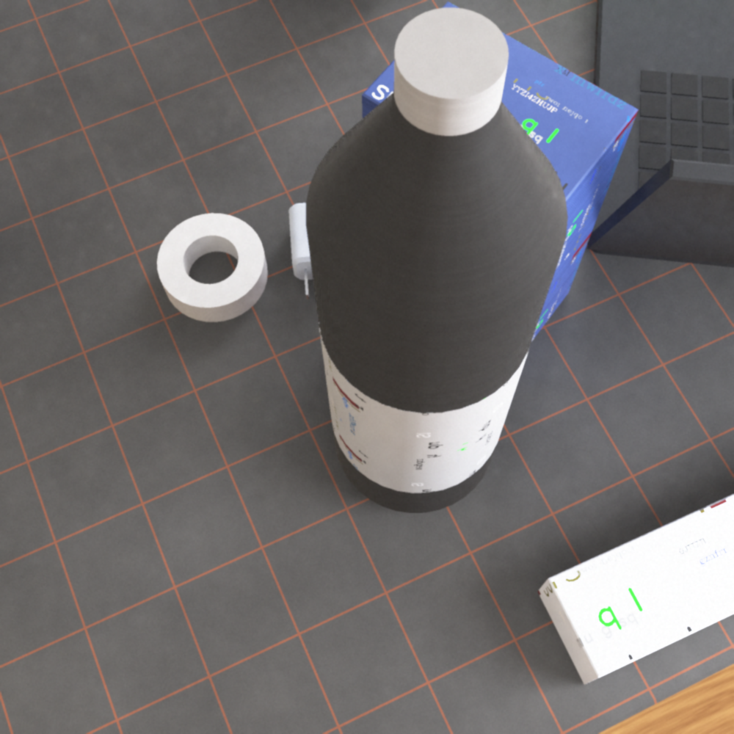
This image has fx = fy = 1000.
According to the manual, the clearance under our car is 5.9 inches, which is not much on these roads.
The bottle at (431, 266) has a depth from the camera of 11.9 inches.
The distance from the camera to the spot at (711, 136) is 23.9 inches.
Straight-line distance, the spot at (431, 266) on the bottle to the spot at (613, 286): 12.1 inches.
